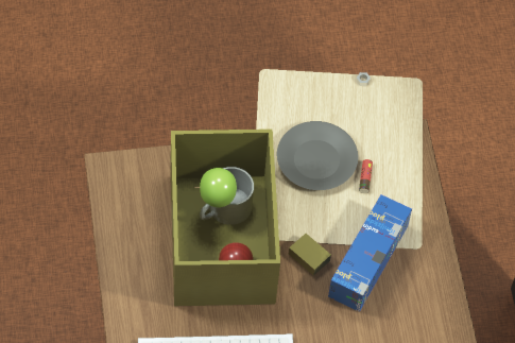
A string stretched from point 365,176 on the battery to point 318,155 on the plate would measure 0.11 metres.
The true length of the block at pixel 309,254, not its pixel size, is 0.08 metres.
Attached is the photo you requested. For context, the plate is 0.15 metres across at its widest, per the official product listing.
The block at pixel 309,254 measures 0.05 metres across.
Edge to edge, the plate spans 0.15 metres.
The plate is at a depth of 3.45 metres.
